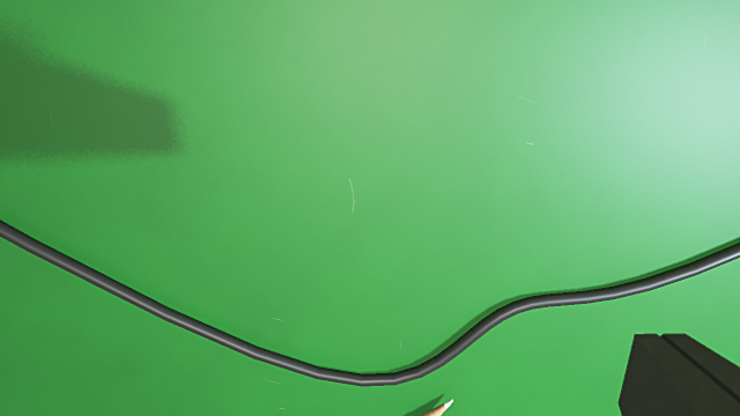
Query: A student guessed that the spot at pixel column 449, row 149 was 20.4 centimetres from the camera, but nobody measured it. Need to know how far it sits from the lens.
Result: around 18.3 centimetres
